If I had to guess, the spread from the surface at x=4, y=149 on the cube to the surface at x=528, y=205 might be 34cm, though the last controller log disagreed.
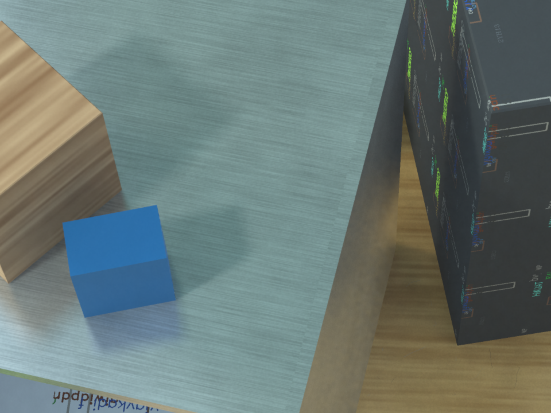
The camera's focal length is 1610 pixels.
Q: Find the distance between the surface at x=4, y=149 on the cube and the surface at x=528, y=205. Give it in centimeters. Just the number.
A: 25.8
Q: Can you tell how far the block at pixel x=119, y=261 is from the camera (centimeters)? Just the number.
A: 57.1
